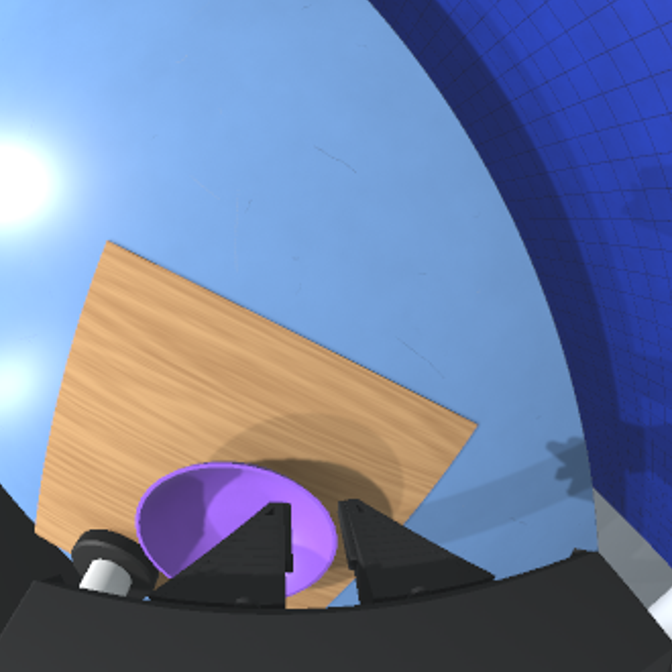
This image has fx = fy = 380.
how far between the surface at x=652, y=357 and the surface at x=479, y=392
374 millimeters
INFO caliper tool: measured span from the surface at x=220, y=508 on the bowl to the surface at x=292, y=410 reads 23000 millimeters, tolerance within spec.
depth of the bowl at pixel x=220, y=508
277 millimeters
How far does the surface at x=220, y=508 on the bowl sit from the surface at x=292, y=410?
About 106 millimeters, going by the photo. Is 23000 millimeters a typo?
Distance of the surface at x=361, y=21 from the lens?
205 millimeters
